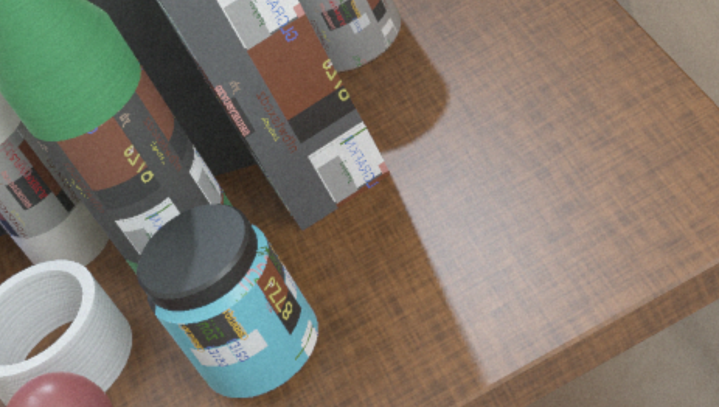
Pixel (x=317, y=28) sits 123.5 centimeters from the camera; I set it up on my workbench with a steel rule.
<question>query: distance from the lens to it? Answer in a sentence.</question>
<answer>Relative to the camera, pixel (x=317, y=28) sits at a depth of 123.5 centimeters.</answer>
